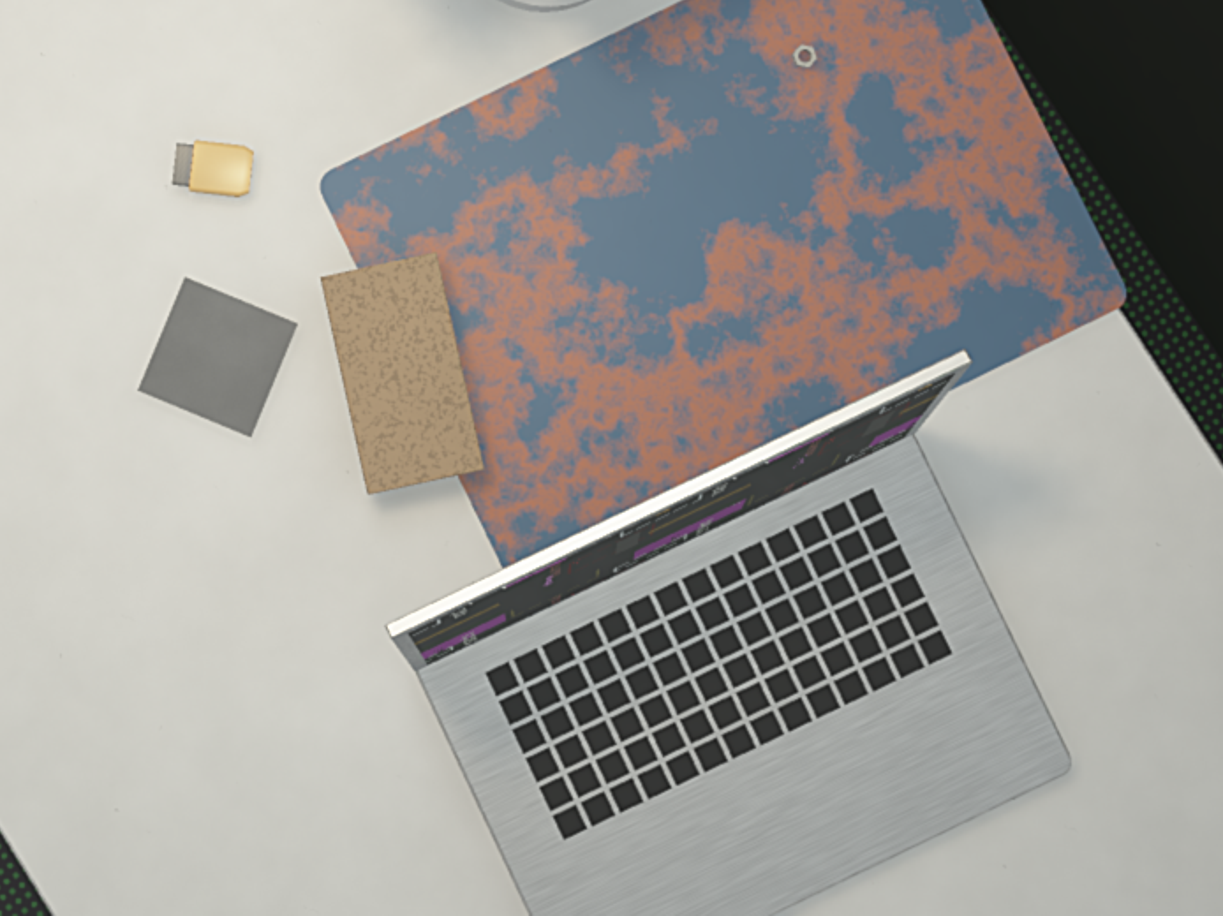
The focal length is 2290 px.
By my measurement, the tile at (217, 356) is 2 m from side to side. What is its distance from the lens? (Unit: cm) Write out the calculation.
2 m can't be right, so I'll go by the picture.
Real size ≈ 7.5 cm
Endpoints: (161, 333), (273, 380)
Size in the image = sqrt((273 - 161)^2 + (380 - 333)^2) = 121 px
Depth = focal length * real size / size in the image = 2290 * 7.5 / 121 = 141.9 cm
